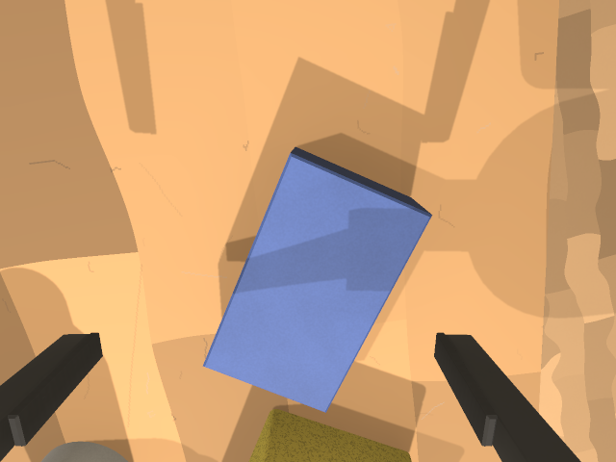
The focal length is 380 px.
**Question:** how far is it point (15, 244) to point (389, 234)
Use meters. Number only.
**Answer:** 0.144

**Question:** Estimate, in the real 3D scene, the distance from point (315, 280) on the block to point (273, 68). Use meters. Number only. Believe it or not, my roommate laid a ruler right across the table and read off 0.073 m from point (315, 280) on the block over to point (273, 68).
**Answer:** 0.073

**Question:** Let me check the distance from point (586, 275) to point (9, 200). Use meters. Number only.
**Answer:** 0.224

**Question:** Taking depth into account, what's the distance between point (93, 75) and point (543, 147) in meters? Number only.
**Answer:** 0.159

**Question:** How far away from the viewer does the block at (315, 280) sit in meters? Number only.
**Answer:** 0.121

